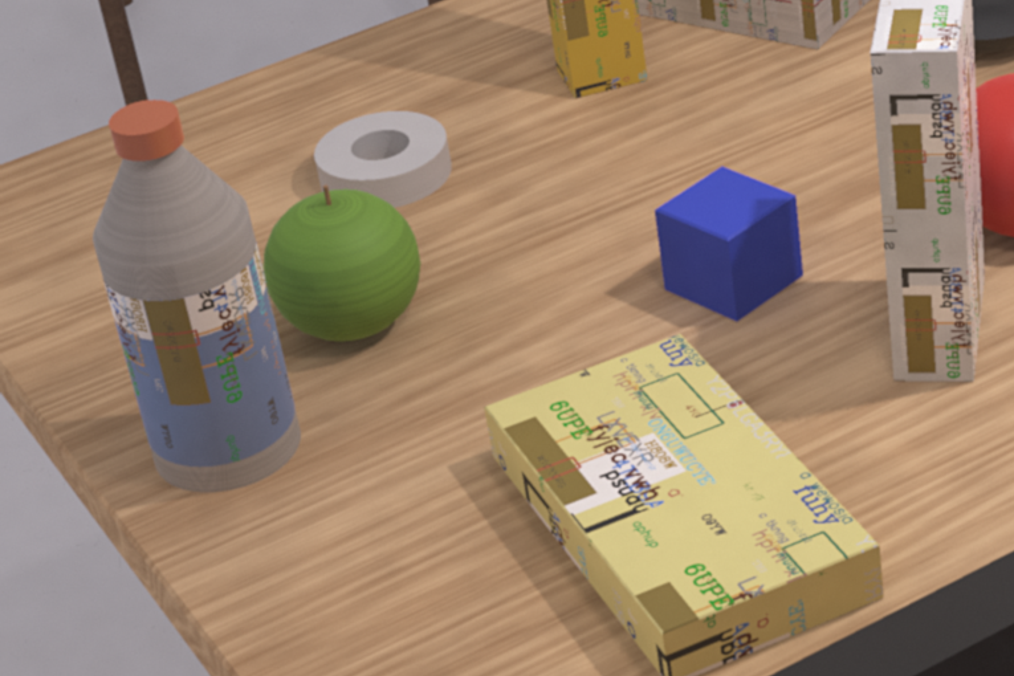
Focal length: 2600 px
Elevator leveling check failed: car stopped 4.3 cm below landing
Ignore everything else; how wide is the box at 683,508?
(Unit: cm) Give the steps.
Depth ≈ 111.7 cm
Opposite edges: (586, 577), (773, 433)
Size in pixels = √((773 − 586)² + (577 − 433)²) = 236 px
Actual size = depth × size in pixels ÷ focal length = 111.7 × 236 ÷ 2600 = 10.1 cm
